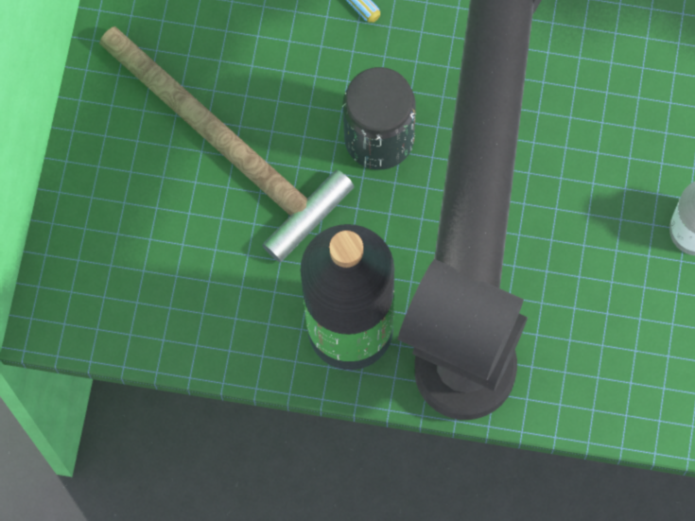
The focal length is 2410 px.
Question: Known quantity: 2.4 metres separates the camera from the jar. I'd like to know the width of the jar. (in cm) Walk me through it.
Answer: Distance = 240.0 cm (as stated)
Edges: (343, 118), (414, 118)
Span in pixels = 414 - 343 = 71 px
Actual span = distance * span in pixels / focal length = 240.0 * 71 / 2410 = 7.1 cm
